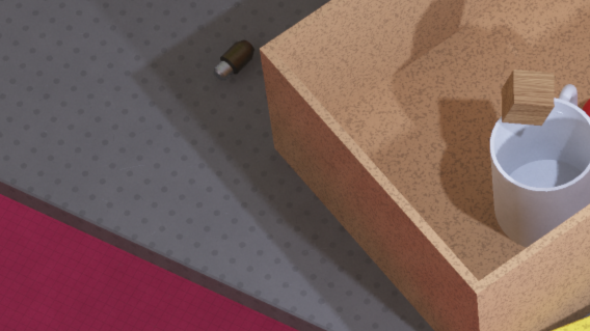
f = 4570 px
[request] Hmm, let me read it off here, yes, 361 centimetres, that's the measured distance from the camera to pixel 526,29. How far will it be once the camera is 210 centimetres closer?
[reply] 151 centimetres
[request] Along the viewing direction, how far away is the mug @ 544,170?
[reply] 354 centimetres
